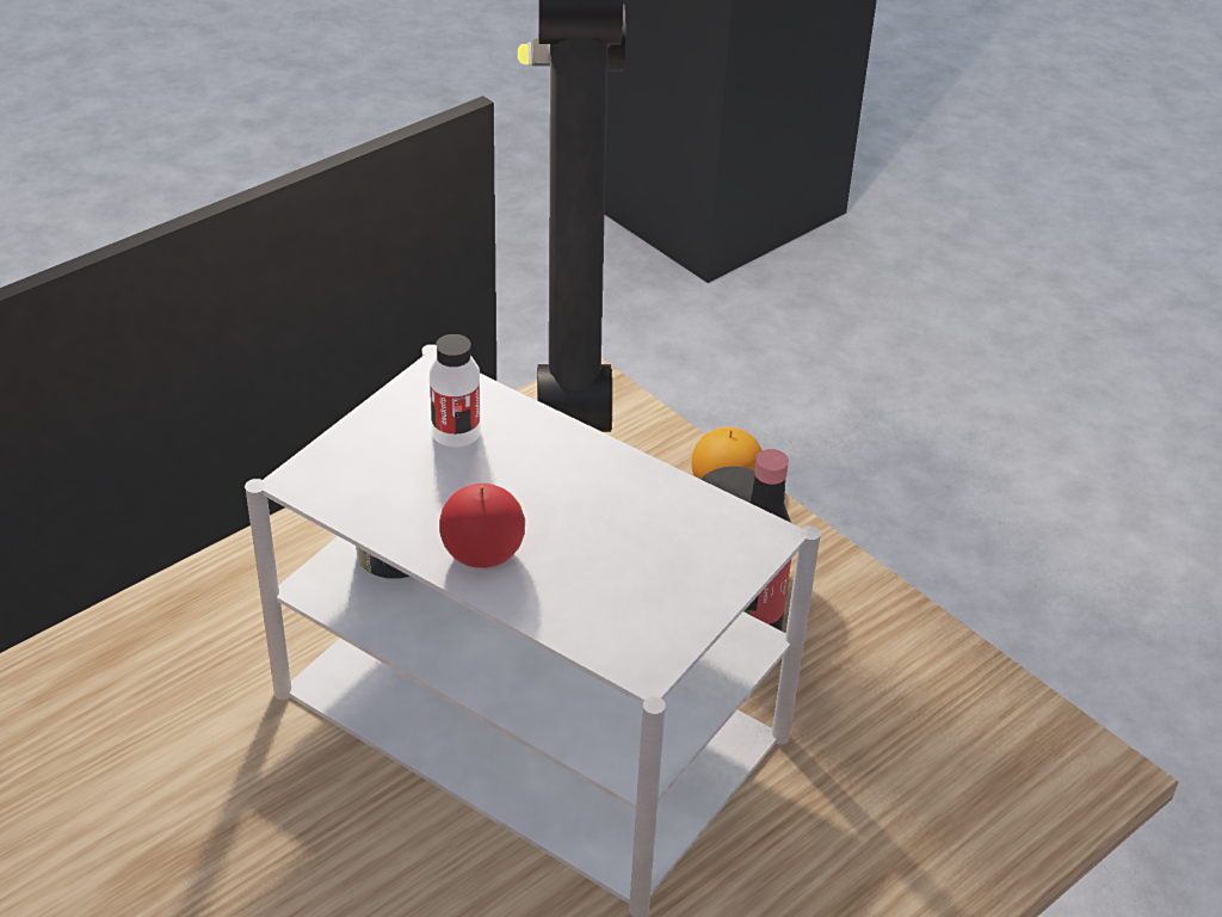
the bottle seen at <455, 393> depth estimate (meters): 1.54
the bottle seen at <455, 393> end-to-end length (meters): 0.1
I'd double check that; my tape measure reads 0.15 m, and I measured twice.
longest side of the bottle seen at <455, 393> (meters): 0.15
